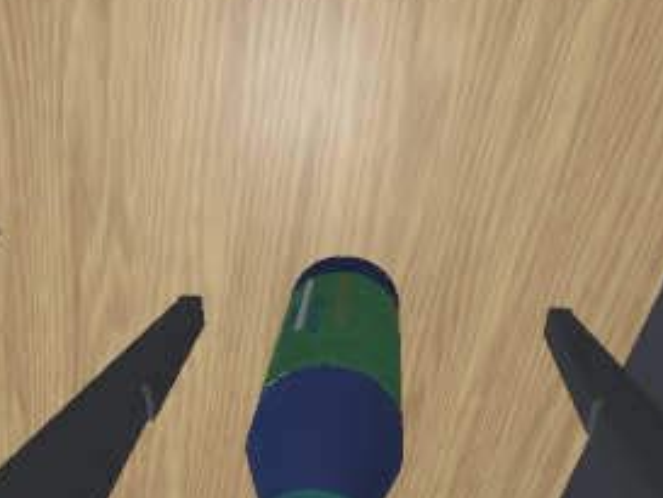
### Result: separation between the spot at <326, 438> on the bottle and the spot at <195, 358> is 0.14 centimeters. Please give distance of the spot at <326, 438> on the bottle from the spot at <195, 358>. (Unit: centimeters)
That 0.14 centimeters doesn't fit this picture. I'd estimate 13.5 centimeters.

